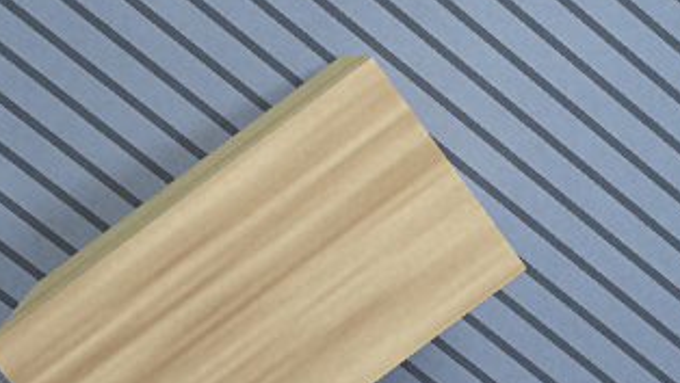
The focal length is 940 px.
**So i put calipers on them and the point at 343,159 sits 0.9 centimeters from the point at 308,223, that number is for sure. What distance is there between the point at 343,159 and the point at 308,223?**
0.9 centimeters

